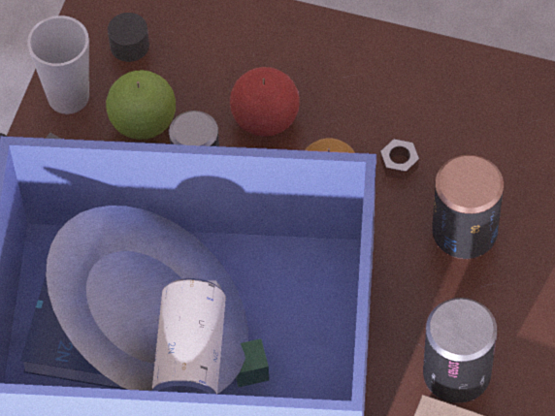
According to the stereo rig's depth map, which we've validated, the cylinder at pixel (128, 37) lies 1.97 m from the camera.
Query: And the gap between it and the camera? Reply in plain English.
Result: The answer is 1.97 m.
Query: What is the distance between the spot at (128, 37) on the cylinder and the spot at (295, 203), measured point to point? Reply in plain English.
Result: 0.24 m
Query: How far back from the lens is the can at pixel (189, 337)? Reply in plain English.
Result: Depth: 1.71 m.
